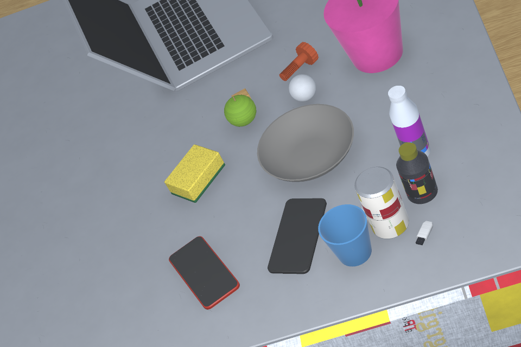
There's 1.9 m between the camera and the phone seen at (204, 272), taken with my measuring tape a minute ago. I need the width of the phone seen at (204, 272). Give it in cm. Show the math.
Distance from the camera ≈ 190.0 cm (as stated)
Edge pixels: (187, 284), (220, 260)
Span in pixels = √((220 - 187)² + (284 - 260)²) = 41 px
Focal length ≈ 1070 px
Real span = distance from the camera × span in pixels / focal length = 190.0 × 41 / 1070 = 7.3 cm
